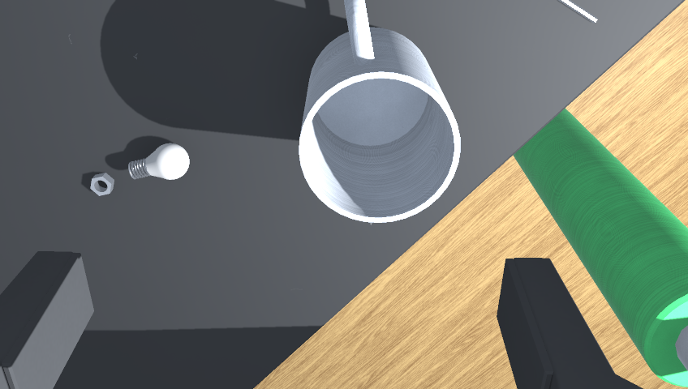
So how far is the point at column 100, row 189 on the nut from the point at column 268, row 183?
112 mm or so.
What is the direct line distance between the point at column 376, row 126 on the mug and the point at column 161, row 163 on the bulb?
About 137 mm.
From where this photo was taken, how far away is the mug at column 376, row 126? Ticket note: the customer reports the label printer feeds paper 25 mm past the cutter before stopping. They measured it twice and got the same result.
Somewhere near 418 mm.
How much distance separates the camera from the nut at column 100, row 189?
Close to 436 mm.
